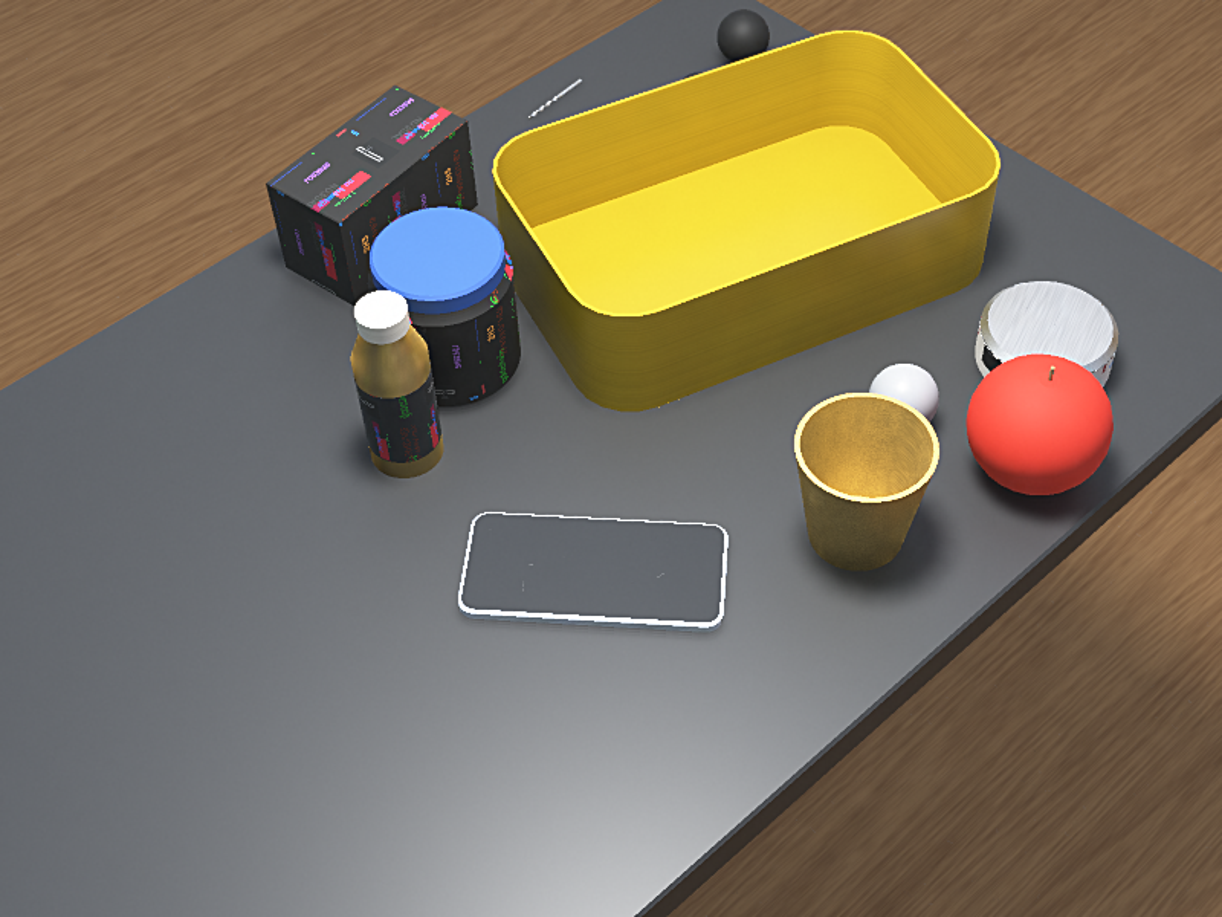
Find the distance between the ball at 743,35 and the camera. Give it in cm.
128 cm
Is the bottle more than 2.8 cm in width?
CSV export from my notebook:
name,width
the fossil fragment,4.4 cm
yes
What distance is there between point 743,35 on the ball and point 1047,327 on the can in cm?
35.5 cm
